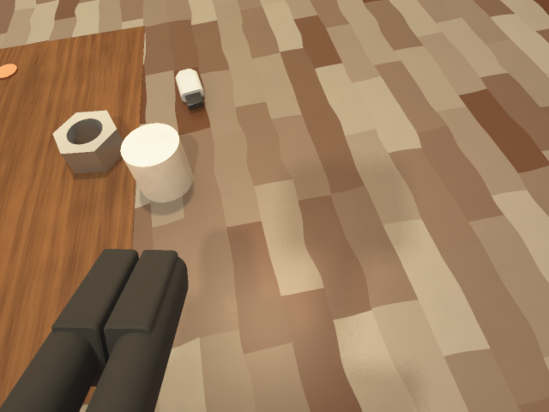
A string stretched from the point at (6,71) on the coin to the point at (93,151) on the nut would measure 16.8 centimetres.
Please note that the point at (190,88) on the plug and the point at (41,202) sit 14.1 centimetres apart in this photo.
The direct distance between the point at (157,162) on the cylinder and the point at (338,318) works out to 14 centimetres.
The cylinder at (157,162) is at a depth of 23.8 centimetres.
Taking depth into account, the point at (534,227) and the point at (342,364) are 14.4 centimetres apart.
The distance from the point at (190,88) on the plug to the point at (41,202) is 14.1 centimetres.
